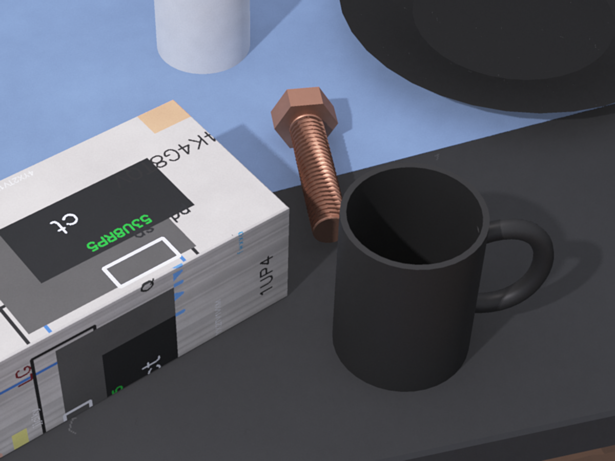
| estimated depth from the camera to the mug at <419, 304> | 25.4 inches |
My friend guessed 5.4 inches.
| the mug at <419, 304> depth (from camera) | 25.4 inches |
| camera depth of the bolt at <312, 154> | 30.3 inches |
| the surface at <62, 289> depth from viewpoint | 25.4 inches |
